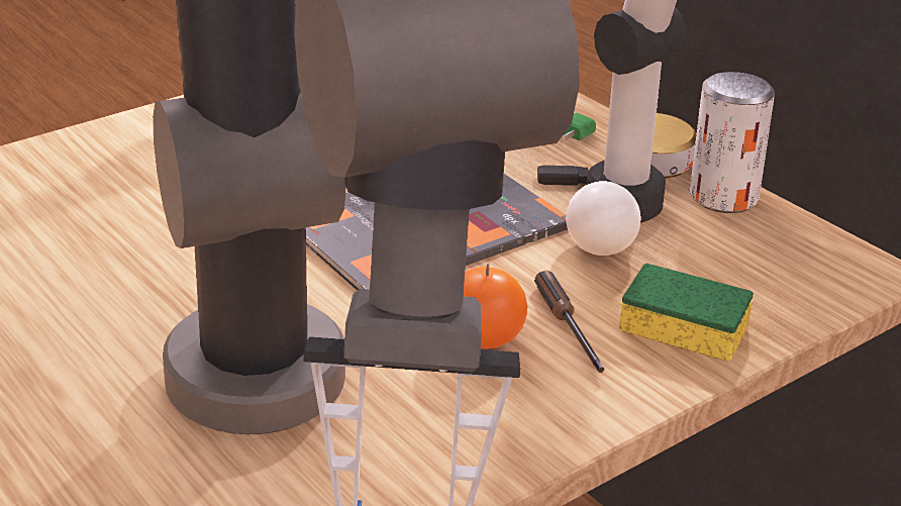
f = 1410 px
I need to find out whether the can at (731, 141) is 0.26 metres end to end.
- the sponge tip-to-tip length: 0.099 metres.
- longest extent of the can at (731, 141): 0.132 metres.
